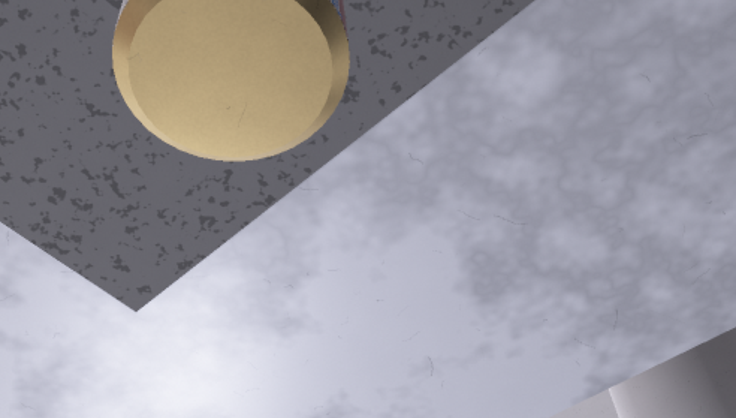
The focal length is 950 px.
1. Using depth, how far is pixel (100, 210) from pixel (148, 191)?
0.023 m
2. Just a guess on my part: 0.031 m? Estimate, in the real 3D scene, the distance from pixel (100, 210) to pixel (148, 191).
0.023 m
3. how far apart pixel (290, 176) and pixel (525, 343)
0.153 m
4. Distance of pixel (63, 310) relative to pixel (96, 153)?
0.094 m
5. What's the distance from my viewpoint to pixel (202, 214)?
0.4 m
